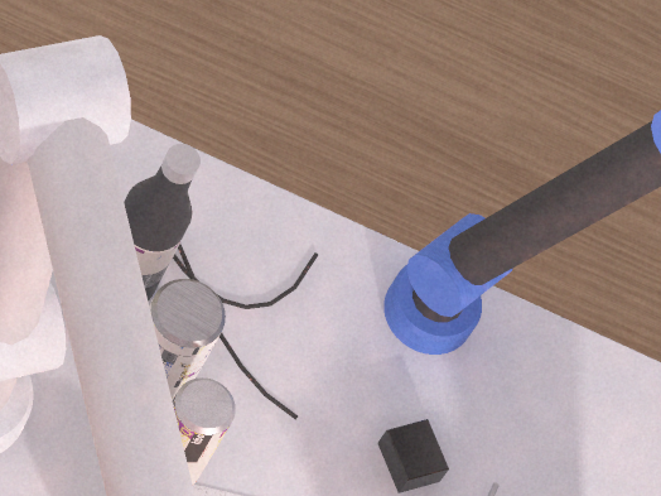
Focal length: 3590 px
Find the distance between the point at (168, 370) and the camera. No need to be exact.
3.1 meters
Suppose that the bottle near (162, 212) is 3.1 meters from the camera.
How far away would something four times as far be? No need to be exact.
12.4 meters
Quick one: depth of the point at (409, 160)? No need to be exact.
4.5 meters
